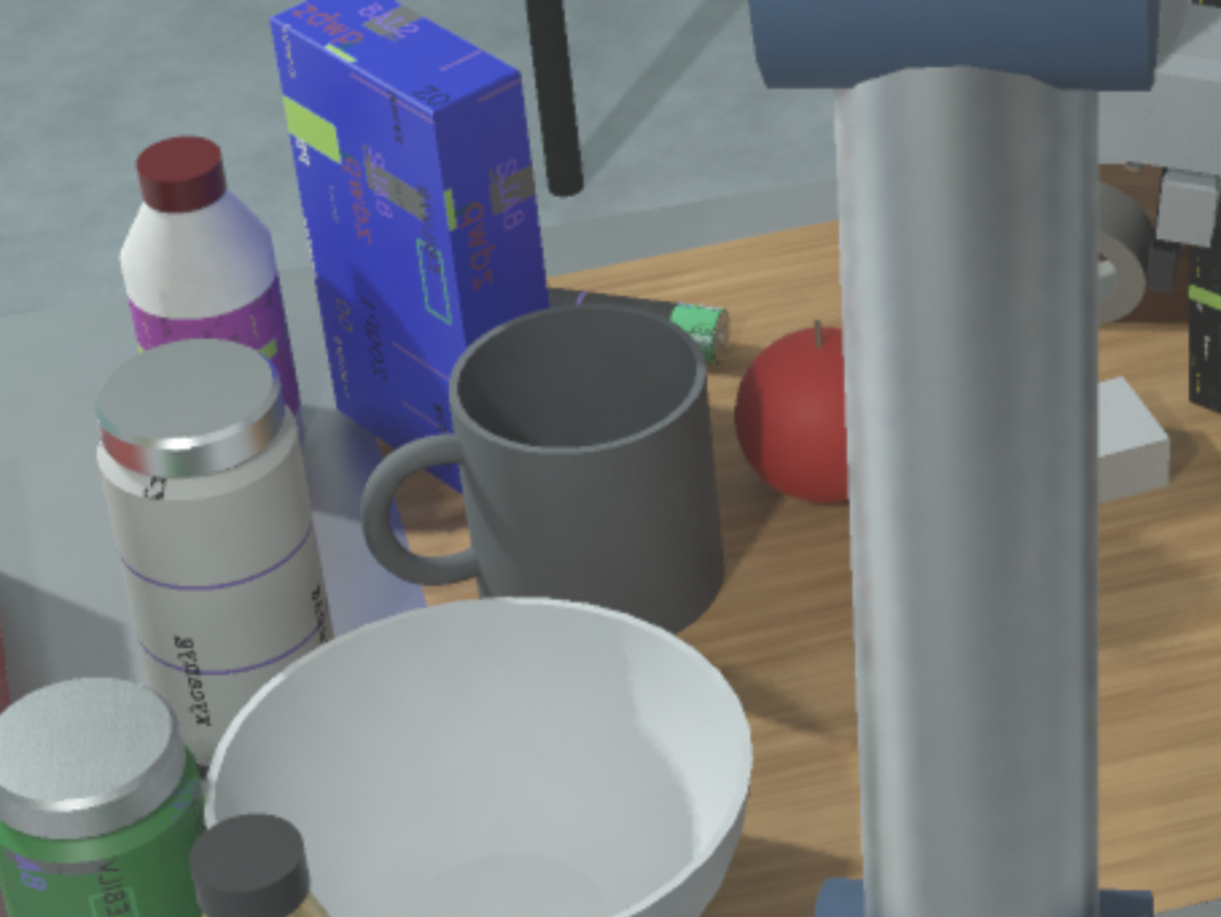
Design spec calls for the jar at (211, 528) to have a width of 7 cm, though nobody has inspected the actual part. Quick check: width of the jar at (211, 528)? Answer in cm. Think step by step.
Distance from the camera ≈ 117.2 cm
Edge pixels: (121, 569), (313, 526)
Size in pixels = sqrt((313 - 121)^2 + (569 - 526)^2) = 197 px
Focal length ≈ 3700 px
Physical size = distance from the camera * size in pixels / focal length = 117.2 * 197 / 3700 = 6.2 cm
